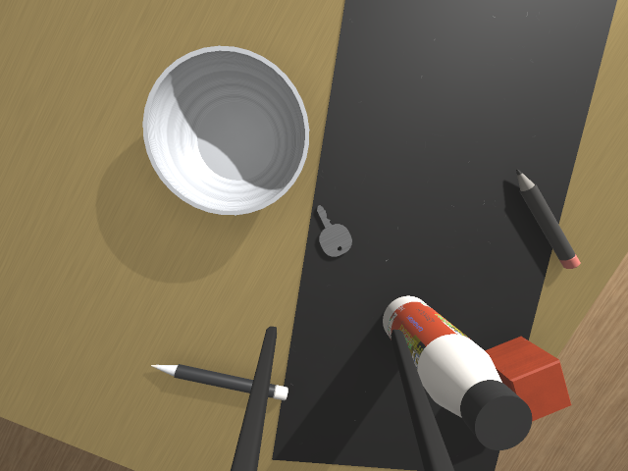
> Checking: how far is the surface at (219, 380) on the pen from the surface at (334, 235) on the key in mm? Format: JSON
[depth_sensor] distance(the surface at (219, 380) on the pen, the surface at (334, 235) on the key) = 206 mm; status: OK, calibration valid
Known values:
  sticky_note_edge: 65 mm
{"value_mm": 206}
